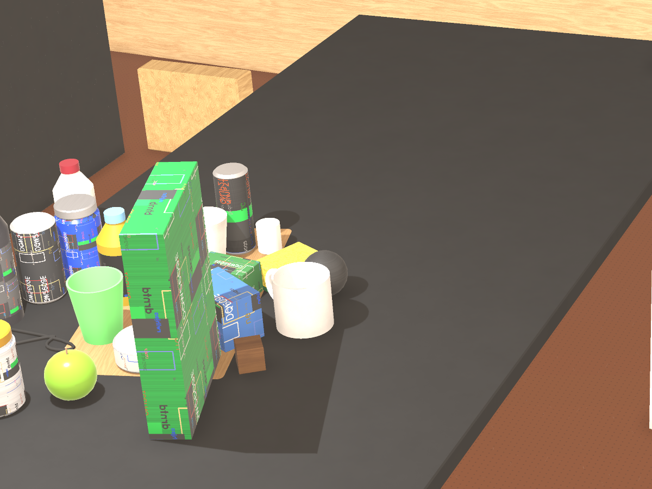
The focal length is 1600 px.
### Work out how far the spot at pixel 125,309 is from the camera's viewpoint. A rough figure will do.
About 2.3 m.

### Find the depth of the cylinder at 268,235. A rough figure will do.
Roughly 2.4 m from the viewpoint.

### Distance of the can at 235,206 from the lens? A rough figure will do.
The camera is 2.4 m from the can at 235,206.

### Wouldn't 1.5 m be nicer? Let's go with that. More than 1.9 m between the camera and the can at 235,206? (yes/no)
yes

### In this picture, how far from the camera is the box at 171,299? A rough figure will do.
I'd estimate 1.9 m.

